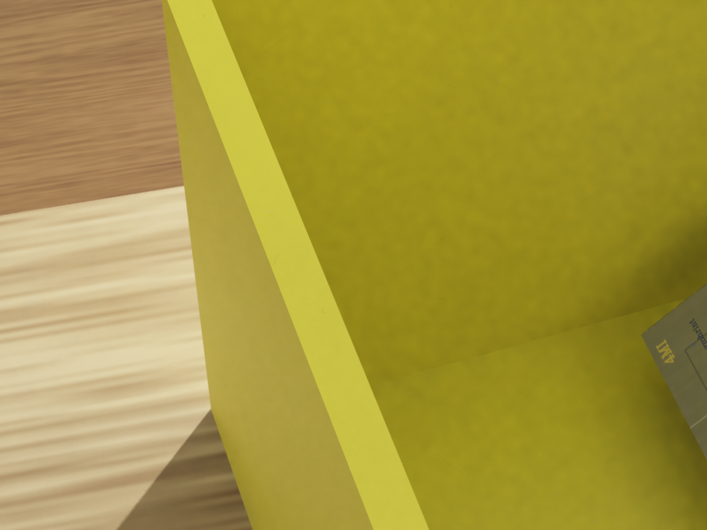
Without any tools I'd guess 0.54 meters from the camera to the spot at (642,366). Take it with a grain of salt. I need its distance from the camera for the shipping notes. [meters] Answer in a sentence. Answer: That's 0.569 meters.
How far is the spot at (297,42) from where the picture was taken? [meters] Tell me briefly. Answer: Somewhere near 0.448 meters.
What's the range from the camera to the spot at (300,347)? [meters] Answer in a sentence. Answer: That's 0.369 meters.
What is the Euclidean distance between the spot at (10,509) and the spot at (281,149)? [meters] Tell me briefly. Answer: Approximately 0.144 meters.
